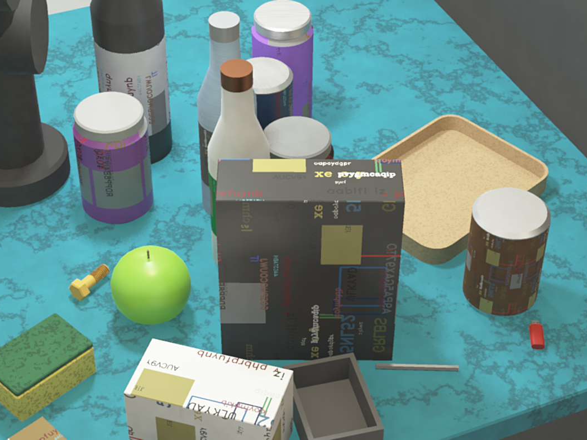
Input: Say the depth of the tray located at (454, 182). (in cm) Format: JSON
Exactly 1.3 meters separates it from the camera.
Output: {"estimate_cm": 130}
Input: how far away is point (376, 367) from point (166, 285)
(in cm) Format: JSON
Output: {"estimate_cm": 19.2}
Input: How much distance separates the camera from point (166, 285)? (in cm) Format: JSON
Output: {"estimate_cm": 111.2}
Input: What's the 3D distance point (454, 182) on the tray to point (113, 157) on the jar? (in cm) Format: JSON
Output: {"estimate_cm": 34.3}
